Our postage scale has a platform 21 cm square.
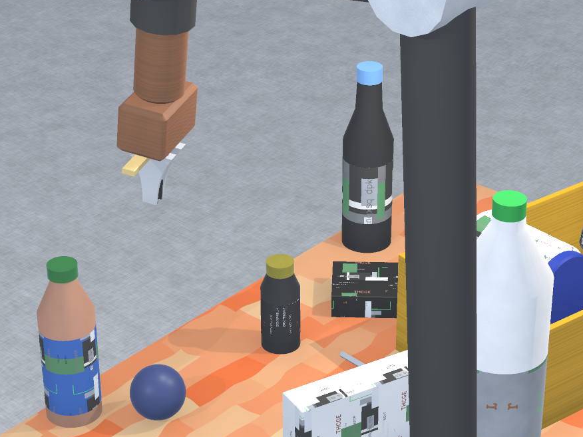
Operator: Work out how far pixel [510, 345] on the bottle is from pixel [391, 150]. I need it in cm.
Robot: Around 50 cm.
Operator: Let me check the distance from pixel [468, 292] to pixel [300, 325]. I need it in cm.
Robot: Around 59 cm.
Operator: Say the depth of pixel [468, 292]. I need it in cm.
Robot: Around 123 cm.
